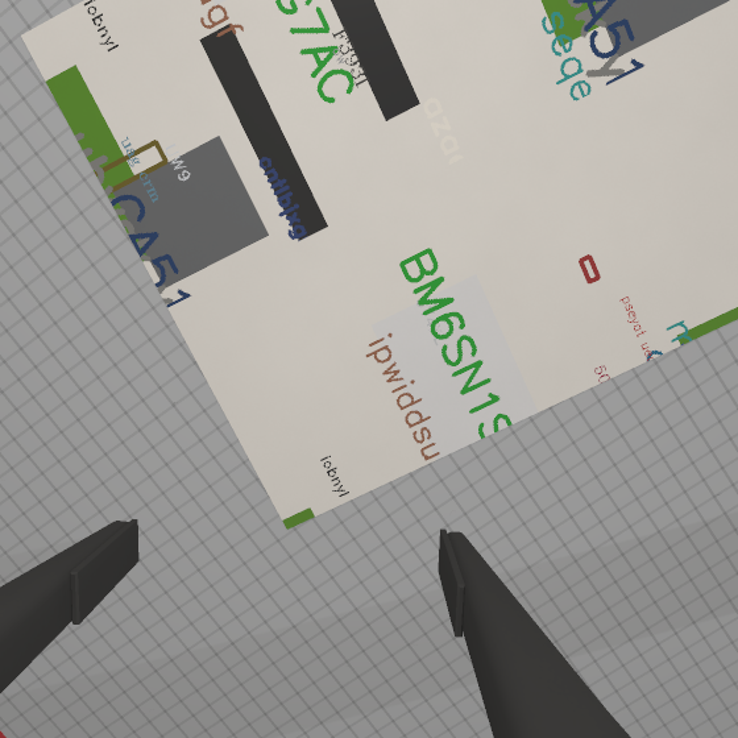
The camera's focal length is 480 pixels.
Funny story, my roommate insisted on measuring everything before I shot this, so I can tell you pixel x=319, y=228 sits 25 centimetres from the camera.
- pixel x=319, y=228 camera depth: 25 centimetres
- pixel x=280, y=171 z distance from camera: 25 centimetres
